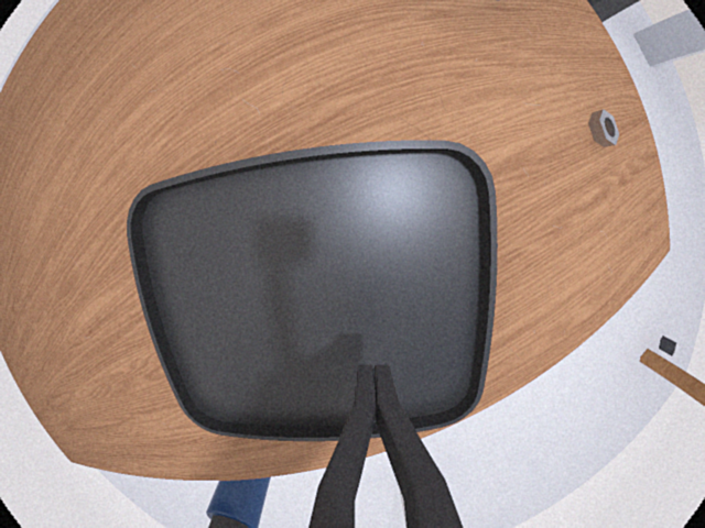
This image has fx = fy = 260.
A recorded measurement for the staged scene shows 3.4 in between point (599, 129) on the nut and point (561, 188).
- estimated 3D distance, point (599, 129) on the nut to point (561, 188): 3.4 in.
